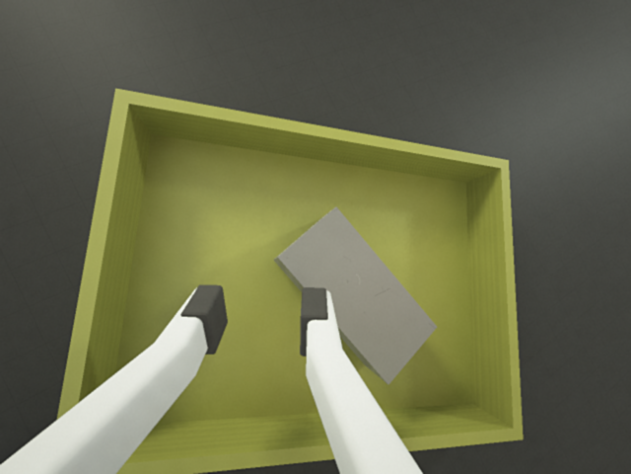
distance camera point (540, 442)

Around 16.6cm

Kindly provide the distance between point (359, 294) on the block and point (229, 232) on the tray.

Around 7.2cm

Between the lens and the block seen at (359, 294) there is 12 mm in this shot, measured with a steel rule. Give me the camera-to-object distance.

That 12 mm doesn't fit this picture. I'd estimate 12.1cm.

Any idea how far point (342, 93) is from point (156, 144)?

Around 11.1cm

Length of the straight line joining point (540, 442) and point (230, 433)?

Around 19.1cm

